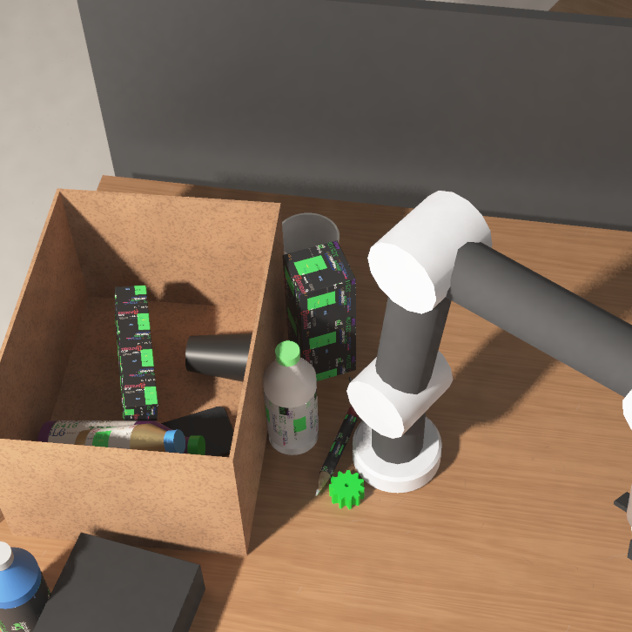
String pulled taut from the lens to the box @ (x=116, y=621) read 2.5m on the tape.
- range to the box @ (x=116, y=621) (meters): 2.5
